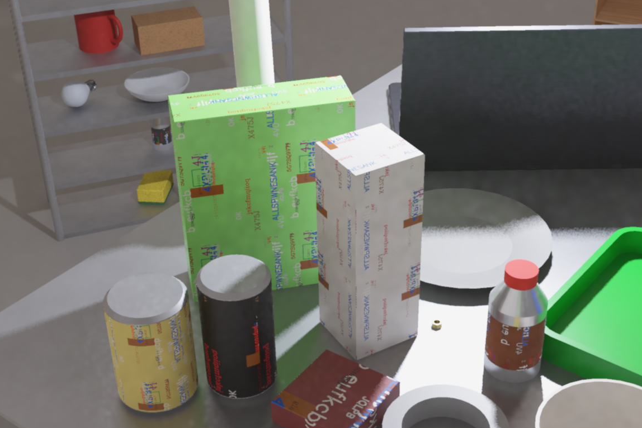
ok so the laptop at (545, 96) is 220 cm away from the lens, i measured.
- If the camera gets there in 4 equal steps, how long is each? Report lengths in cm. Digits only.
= 55
